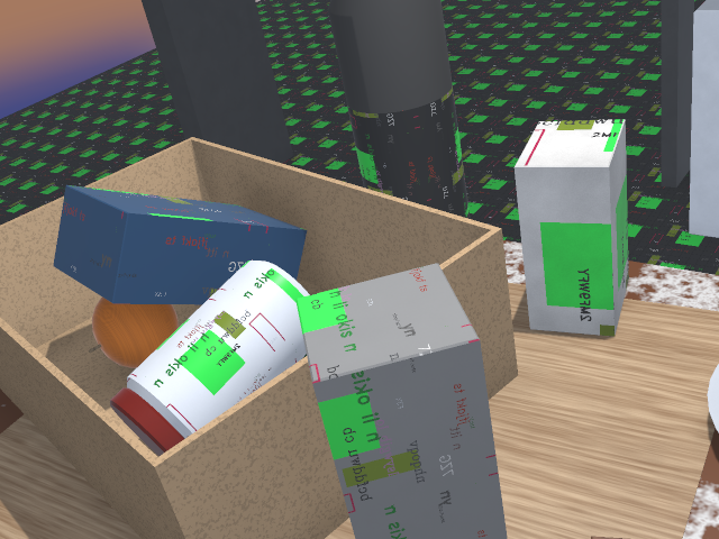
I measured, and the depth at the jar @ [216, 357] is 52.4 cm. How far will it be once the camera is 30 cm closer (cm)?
22.4 cm
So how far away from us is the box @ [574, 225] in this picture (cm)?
55.8 cm
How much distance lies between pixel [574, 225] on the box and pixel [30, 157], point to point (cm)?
412.4 cm
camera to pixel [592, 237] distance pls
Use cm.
55.7 cm
